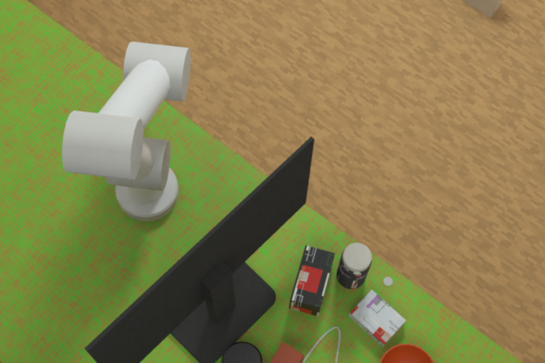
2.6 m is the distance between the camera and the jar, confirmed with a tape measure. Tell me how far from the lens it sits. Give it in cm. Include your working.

Distance from the camera = 260.0 cm (as stated)
There's nothing to calculate: the depth is 260.0 cm.
